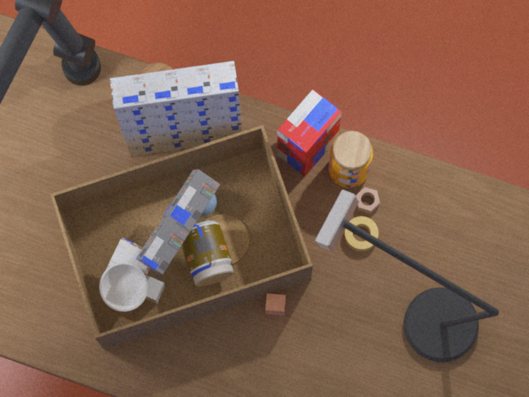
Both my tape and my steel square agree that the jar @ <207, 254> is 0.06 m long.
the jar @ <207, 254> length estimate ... 0.06 m.
